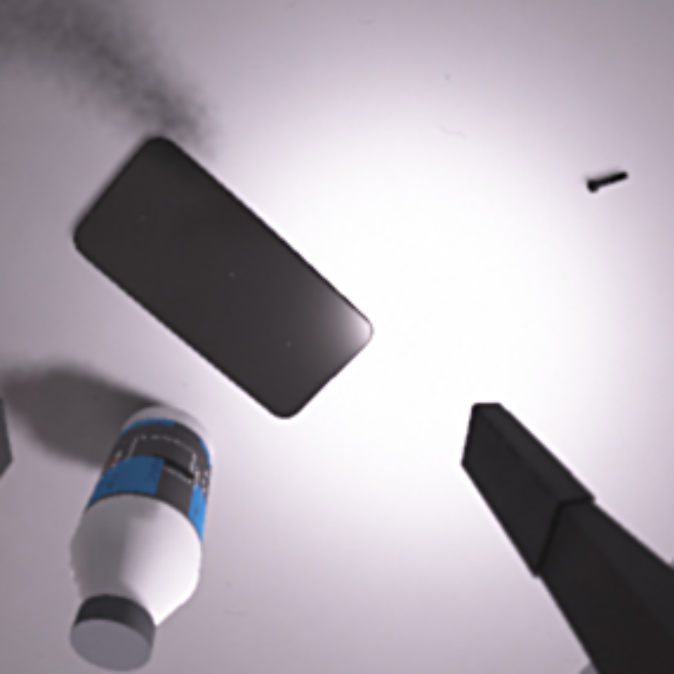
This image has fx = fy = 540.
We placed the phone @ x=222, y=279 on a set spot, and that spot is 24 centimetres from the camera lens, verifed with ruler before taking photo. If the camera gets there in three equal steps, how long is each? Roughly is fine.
8 centimetres.
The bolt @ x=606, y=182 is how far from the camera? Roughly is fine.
Approximately 26 centimetres.
